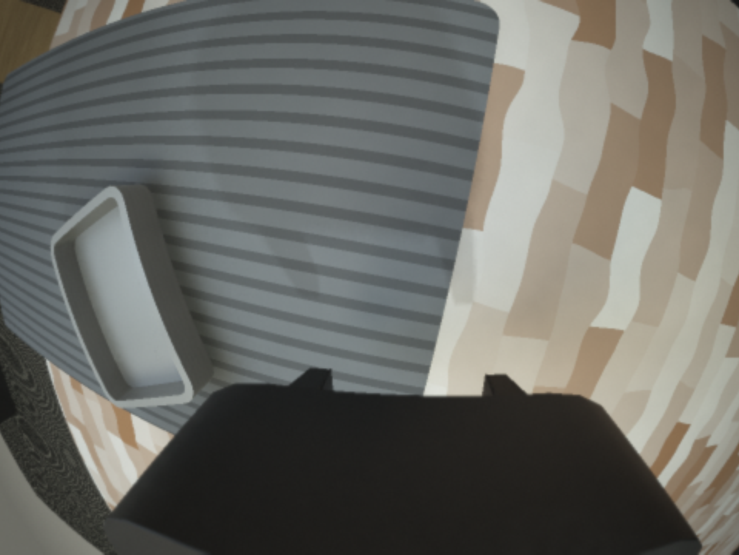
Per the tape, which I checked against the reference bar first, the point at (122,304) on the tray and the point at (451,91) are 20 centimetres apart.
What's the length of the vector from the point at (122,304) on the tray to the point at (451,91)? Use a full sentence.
A string stretched from the point at (122,304) on the tray to the point at (451,91) would measure 20 centimetres.
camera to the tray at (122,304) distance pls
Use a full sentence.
In camera coordinates, the tray at (122,304) has a depth of 15.7 centimetres.
